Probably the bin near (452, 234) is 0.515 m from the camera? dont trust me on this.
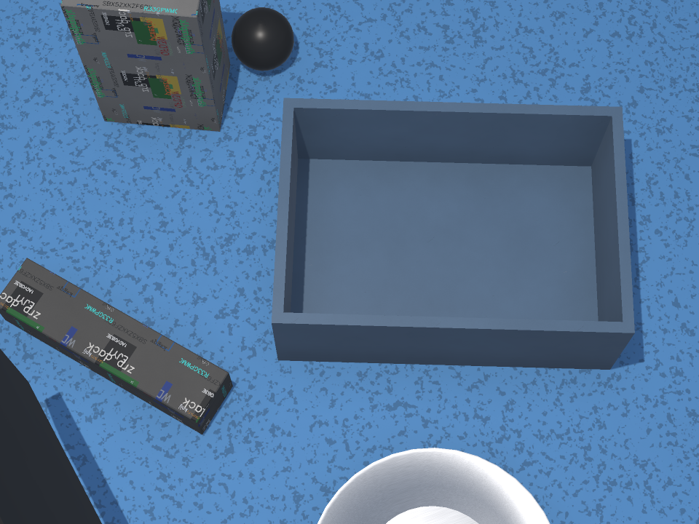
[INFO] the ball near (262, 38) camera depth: 1.012 m
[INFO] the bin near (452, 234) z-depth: 0.999 m
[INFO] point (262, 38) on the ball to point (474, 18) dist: 0.188 m
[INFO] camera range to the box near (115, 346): 0.929 m
